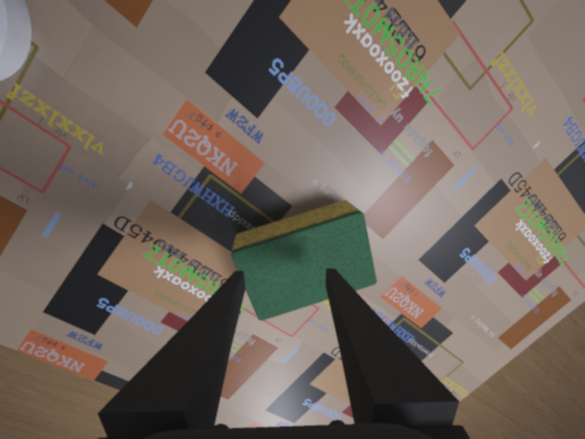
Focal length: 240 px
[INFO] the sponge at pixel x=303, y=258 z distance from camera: 20.4 cm
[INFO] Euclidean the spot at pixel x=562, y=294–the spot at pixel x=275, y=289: 37.5 cm
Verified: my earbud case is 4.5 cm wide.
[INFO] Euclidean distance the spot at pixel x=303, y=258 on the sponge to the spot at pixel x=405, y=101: 16.1 cm
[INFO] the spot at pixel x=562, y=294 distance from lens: 31.2 cm
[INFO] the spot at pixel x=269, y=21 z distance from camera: 18.2 cm
